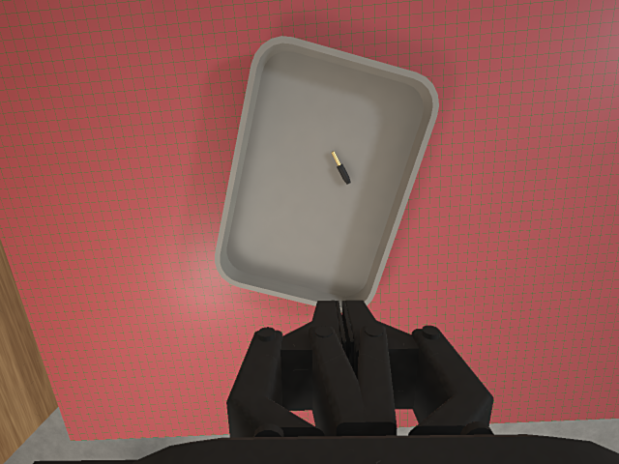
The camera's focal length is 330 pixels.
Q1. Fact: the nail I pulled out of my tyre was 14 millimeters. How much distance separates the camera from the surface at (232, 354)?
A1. 472 millimeters

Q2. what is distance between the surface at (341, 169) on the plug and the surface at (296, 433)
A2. 346 millimeters

